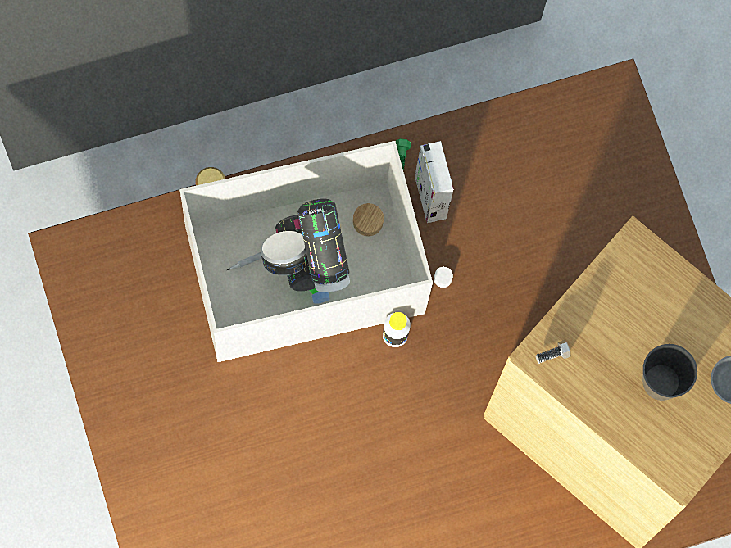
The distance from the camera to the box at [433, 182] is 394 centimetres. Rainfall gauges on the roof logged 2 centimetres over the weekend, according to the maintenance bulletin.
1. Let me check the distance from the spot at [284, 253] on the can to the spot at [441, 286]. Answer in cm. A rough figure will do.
33 centimetres
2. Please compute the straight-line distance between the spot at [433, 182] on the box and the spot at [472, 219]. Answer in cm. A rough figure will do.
20 centimetres
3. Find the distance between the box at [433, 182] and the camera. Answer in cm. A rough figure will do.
394 centimetres
